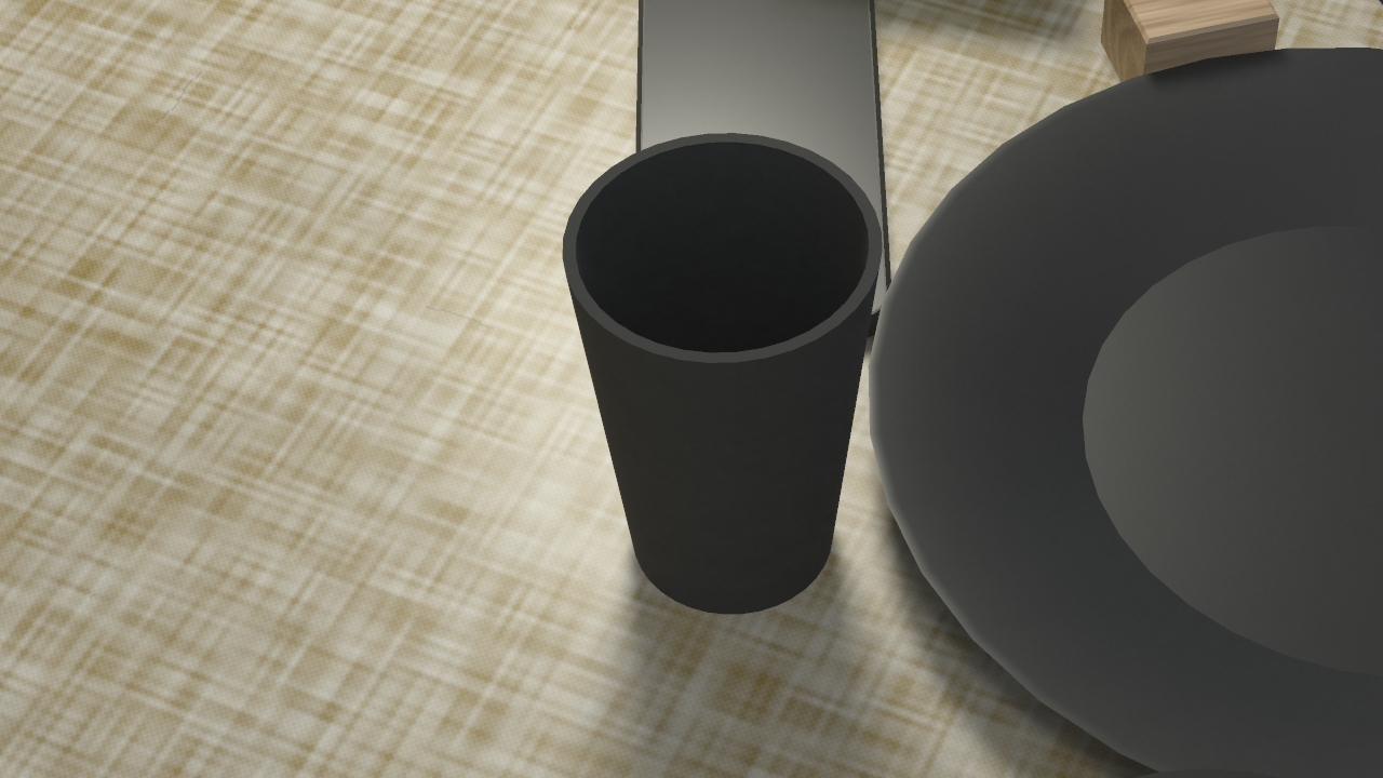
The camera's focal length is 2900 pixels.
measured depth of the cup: 64.5 cm
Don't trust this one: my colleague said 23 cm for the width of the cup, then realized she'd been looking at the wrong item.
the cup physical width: 6.5 cm
